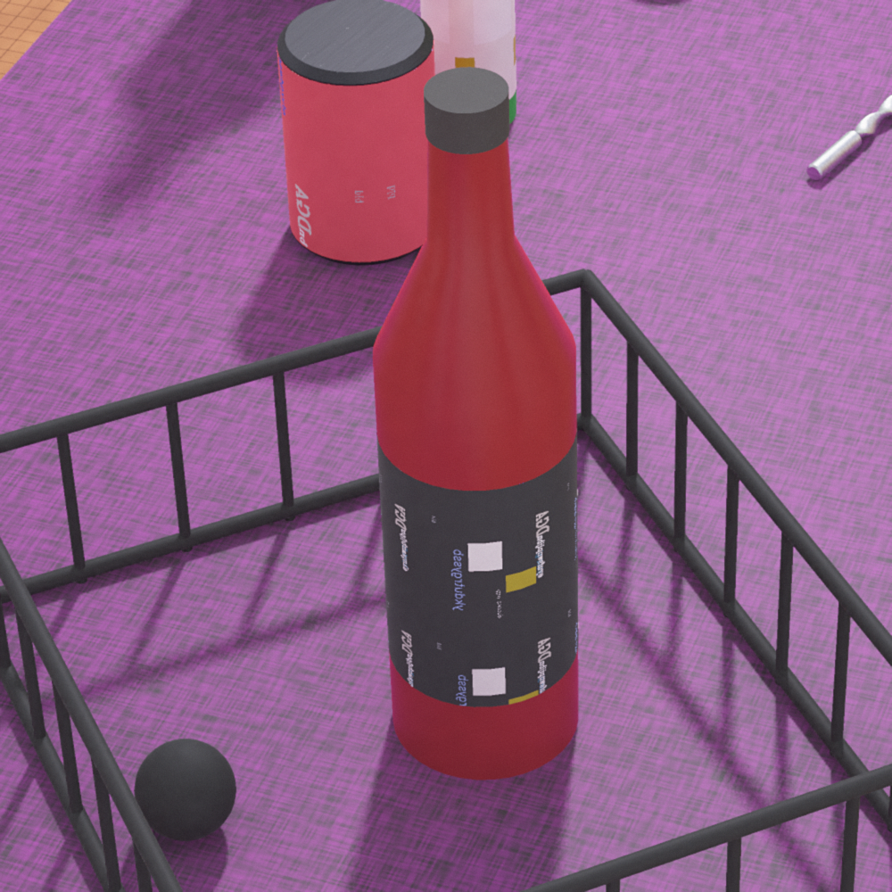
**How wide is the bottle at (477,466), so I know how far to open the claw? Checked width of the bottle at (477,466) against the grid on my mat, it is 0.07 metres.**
0.07 metres

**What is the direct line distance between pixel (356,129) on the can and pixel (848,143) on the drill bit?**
roughly 0.25 metres

